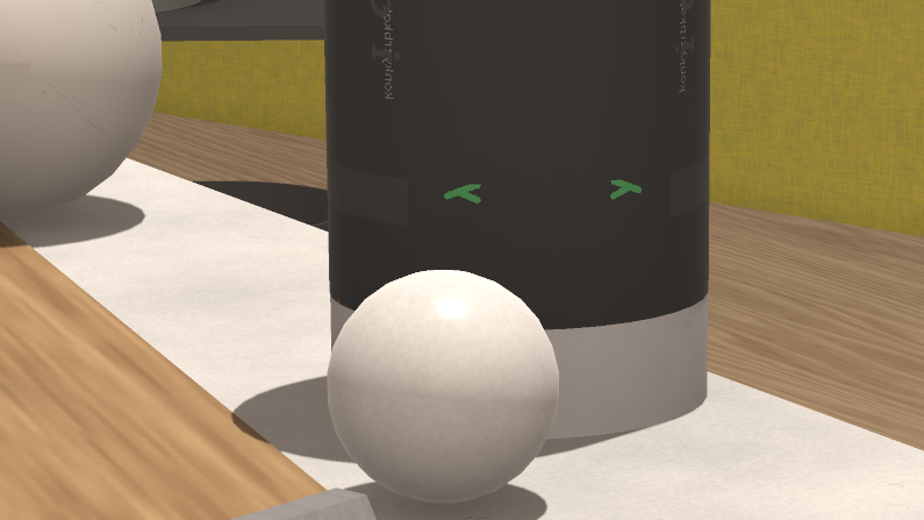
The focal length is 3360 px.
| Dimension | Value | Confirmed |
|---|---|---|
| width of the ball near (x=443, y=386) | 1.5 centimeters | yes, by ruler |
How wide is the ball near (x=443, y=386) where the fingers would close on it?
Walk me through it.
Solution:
Actual size ≈ 1.5 cm (as stated)
So the width is 1.5 cm.
